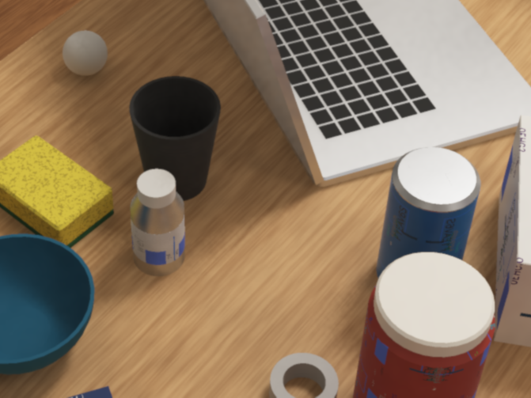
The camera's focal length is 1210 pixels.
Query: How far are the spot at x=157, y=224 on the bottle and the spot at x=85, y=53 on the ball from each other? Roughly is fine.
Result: 10 inches
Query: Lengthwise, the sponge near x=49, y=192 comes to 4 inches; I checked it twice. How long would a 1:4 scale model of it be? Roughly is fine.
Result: 1 inch
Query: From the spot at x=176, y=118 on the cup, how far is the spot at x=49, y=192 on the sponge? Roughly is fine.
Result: 5 inches
